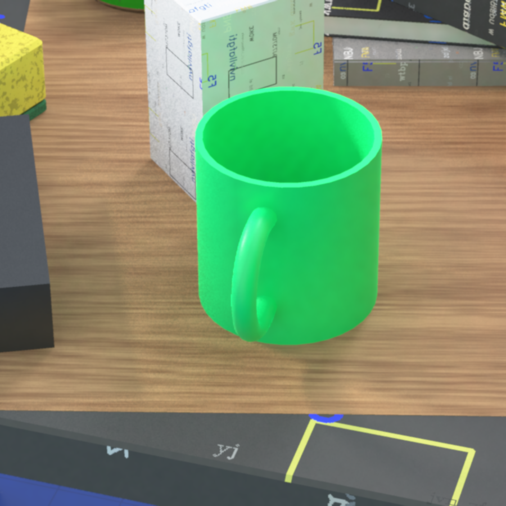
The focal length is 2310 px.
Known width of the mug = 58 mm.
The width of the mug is 58 mm.
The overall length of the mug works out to 84 mm.
